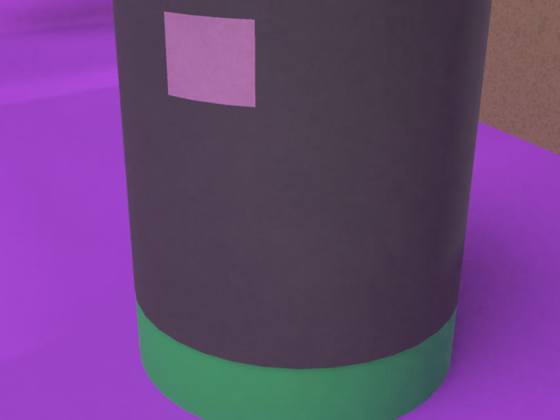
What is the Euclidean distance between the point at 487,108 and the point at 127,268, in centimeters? Approx. 17.6 centimeters.
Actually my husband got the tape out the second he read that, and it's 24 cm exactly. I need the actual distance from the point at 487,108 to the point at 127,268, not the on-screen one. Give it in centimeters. 24 centimeters.
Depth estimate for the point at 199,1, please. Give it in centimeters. Approx. 15.5 centimeters.
